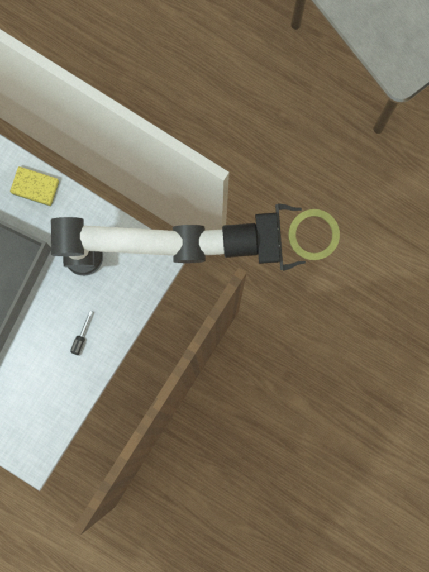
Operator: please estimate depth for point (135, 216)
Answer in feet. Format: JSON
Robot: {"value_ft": 14.4}
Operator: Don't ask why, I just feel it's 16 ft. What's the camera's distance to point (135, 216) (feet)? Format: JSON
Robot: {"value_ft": 14.4}
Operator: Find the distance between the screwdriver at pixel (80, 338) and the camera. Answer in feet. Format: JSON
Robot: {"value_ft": 11.3}
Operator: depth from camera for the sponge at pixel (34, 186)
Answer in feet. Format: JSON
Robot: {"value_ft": 11.3}
